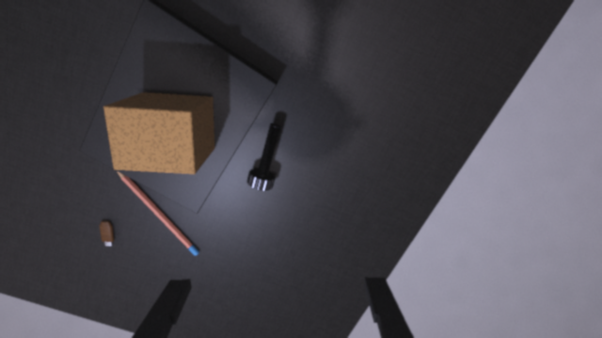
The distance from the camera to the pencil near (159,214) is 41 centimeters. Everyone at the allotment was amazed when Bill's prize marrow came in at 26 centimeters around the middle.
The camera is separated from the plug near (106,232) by 42 centimeters.
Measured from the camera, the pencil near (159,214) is 41 centimeters away.
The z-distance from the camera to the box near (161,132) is 27 centimeters.
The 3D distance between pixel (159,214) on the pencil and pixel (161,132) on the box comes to 17 centimeters.
